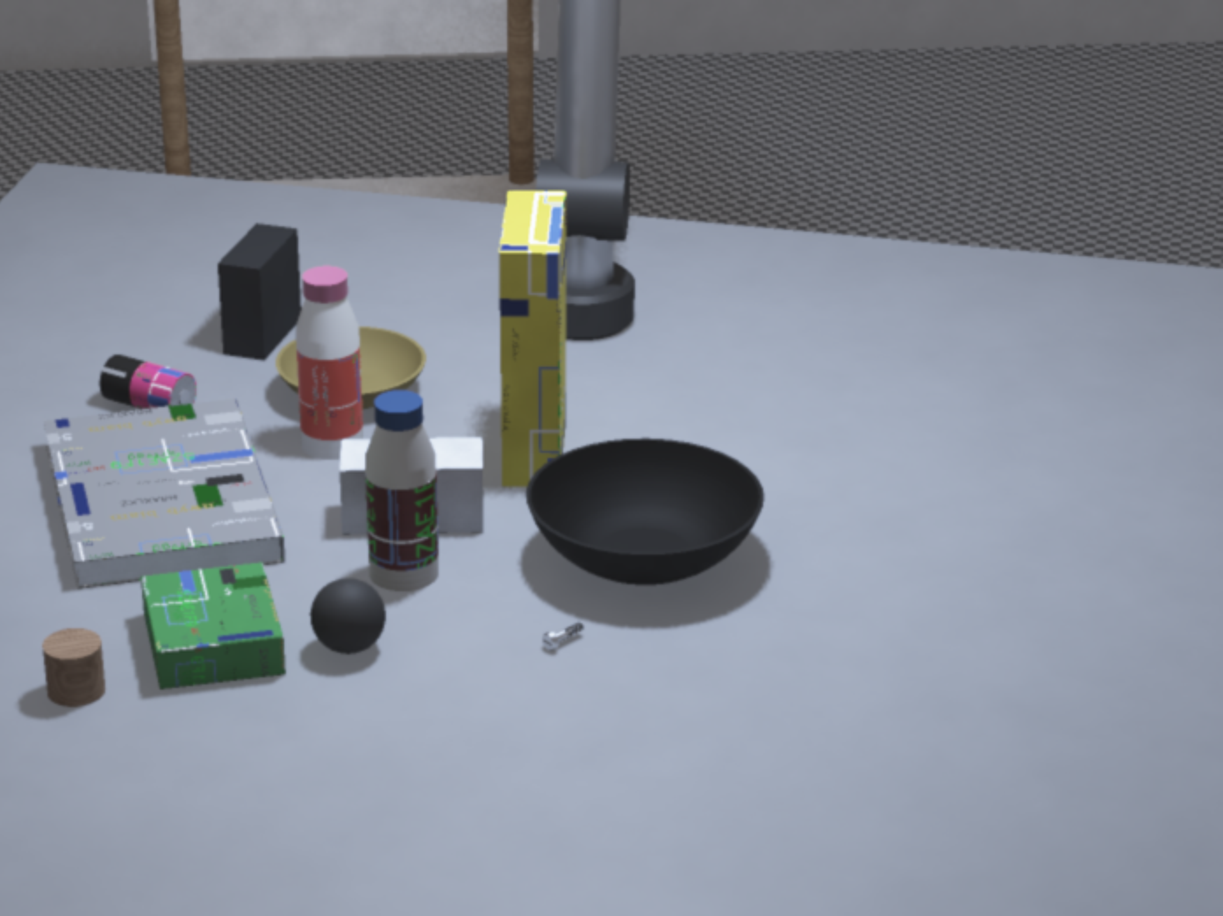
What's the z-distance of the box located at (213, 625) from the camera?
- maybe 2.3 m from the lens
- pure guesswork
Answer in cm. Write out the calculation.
True size ~ 8.0 cm
Opposite edges: (148, 633), (278, 617)
Size in the image = sqrt((278 - 148)**2 + (633 - 617)**2) = 131 px
Focal length ~ 3120 px
Depth = focal length * true size / size in the image = 3120 * 8.0 / 131 = 190.5 cm
